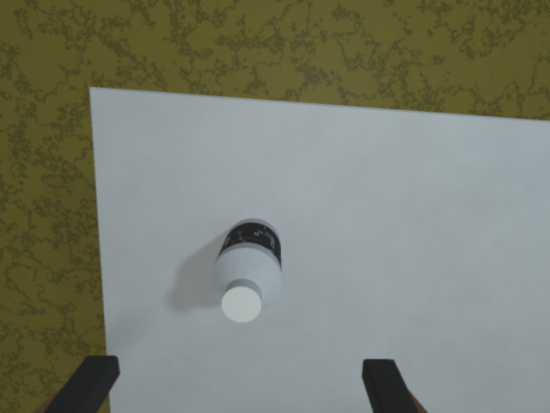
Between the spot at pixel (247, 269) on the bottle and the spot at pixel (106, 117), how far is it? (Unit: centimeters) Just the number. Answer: 21.6
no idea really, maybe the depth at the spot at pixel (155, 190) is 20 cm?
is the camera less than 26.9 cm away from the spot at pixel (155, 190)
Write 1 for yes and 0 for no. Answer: 0
